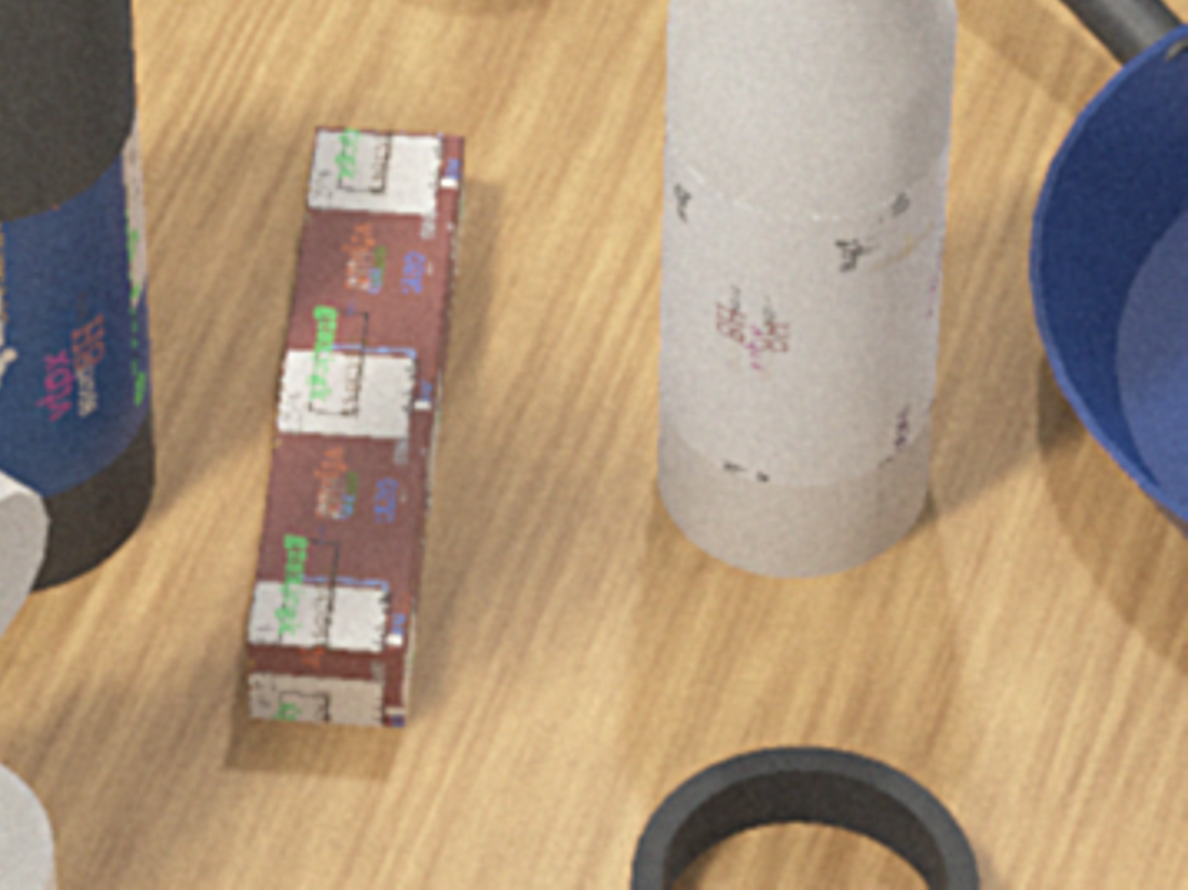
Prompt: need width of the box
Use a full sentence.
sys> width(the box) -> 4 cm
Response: The span of the box from edge to edge is 4 cm.

